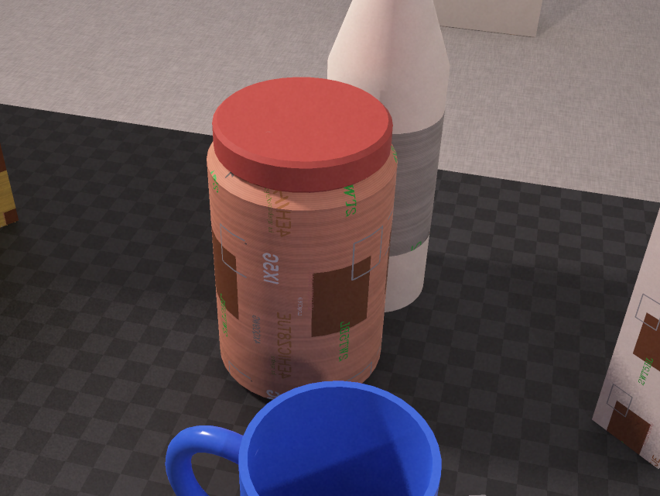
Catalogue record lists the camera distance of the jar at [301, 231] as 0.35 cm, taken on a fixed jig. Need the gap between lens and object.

About 0.354 m, going by the photo. Is 0.35 cm a typo?

